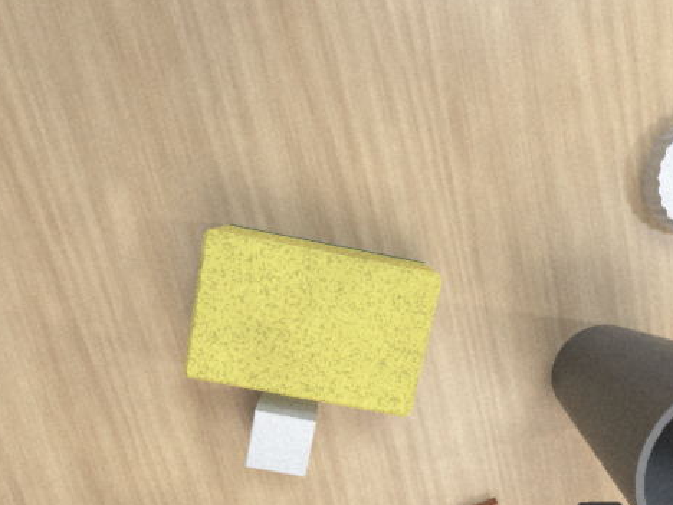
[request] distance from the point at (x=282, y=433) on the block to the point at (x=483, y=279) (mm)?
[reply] 128 mm.
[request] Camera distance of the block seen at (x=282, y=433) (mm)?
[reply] 231 mm.
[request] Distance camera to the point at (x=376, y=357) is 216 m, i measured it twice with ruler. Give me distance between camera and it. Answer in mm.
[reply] It looks closer to 216 mm, so I'd double-check that 216 m.
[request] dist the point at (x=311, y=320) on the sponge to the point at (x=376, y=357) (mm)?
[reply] 34 mm.
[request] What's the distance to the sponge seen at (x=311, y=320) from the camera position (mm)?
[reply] 214 mm.
